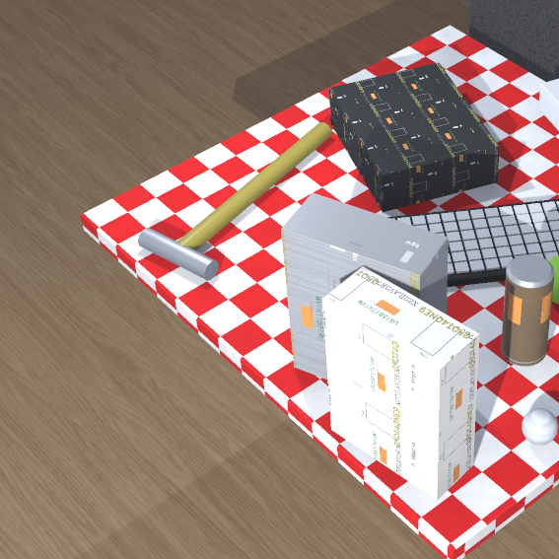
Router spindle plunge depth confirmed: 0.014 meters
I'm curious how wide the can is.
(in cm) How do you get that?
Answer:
Distance ≈ 147.9 cm
Endpoints: (504, 308), (550, 312)
Size in pixels = √((550 - 504)² + (312 - 308)²) = 46 px
Focal length ≈ 1330 px
Actual size = distance × size in pixels / focal length = 147.9 × 46 / 1330 = 5.1 cm
